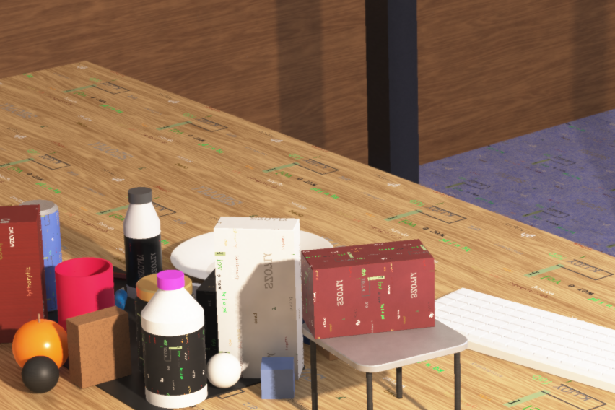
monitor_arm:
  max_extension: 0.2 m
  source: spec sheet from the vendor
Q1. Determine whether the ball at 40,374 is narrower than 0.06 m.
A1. yes

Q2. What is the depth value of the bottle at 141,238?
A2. approx. 2.78 m

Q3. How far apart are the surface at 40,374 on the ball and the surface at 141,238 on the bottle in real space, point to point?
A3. approx. 0.31 m

